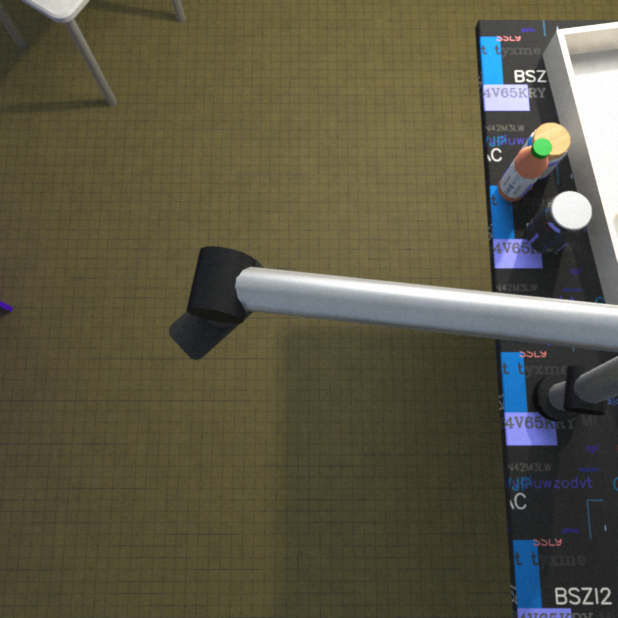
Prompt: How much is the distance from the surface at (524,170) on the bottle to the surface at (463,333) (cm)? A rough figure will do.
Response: 56

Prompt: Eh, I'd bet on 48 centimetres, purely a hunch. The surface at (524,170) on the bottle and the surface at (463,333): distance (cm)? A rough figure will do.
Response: 56

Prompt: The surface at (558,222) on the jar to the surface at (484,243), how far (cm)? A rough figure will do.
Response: 105

